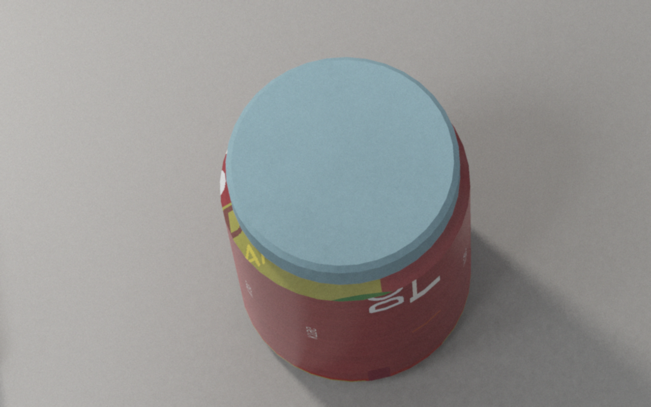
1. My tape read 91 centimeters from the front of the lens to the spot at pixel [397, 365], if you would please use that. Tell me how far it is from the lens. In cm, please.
91
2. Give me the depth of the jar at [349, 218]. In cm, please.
83.6
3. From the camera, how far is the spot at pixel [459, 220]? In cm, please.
85.2
